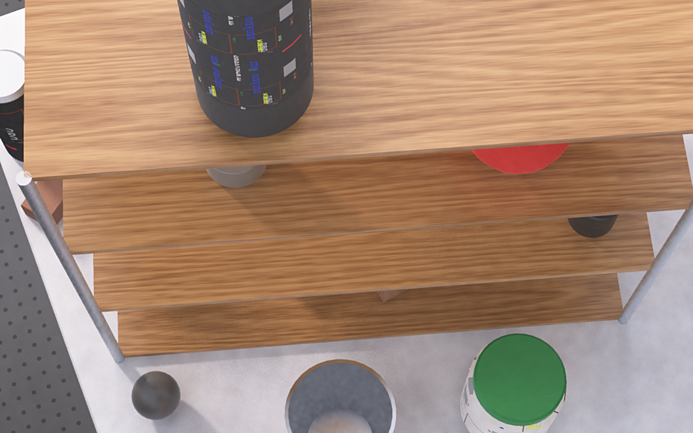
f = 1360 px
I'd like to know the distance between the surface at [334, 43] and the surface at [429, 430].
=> 44.4 cm
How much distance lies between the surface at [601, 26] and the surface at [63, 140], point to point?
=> 35.7 cm
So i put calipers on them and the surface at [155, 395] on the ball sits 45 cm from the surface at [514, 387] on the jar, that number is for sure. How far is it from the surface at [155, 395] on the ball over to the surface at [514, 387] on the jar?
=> 45 cm
